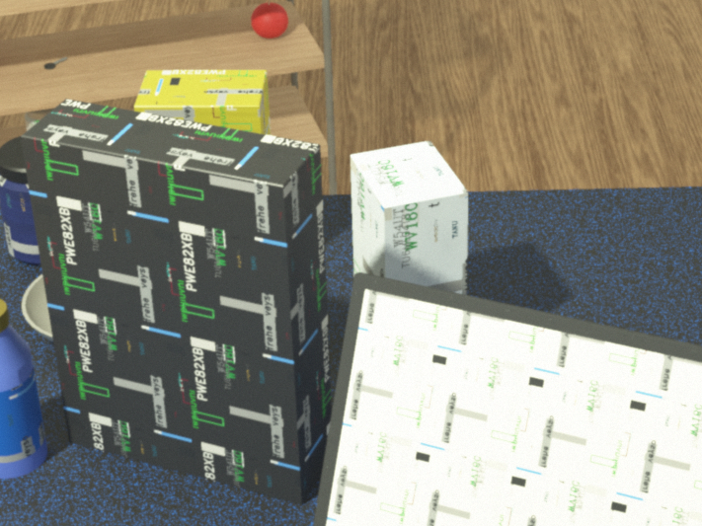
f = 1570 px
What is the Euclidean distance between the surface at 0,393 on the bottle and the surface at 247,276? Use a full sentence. Going straight from the surface at 0,393 on the bottle to the surface at 247,276 covers 214 mm.
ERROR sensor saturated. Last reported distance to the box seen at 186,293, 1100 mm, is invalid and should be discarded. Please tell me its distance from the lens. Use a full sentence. The range from the camera to the box seen at 186,293 is 1047 mm.
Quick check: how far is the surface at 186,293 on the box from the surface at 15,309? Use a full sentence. The straight-line distance between the surface at 186,293 on the box and the surface at 15,309 is 328 mm.
